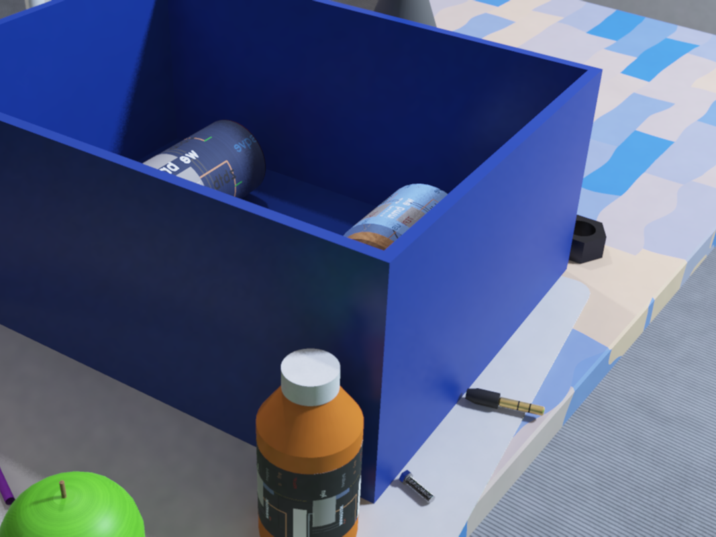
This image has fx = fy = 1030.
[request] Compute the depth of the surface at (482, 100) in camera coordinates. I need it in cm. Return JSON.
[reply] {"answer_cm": 78}
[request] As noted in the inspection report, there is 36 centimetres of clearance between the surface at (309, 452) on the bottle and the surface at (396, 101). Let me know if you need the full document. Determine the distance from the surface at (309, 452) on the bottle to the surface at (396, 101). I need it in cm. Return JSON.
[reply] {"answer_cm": 36}
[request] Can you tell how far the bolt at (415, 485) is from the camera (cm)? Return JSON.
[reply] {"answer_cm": 58}
